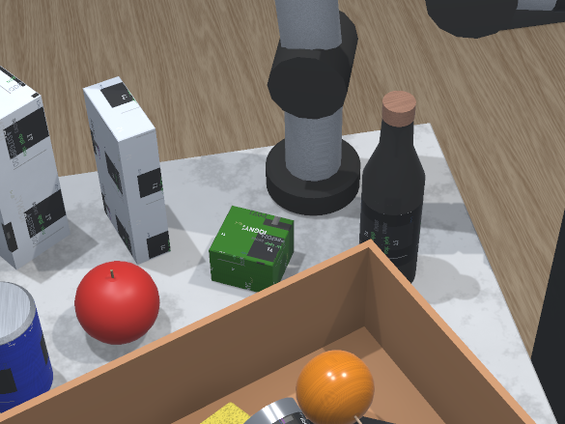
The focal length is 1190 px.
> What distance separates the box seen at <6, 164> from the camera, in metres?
About 1.147 m
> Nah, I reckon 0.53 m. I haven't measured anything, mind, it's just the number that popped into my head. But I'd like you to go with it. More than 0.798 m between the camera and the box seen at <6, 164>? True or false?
True
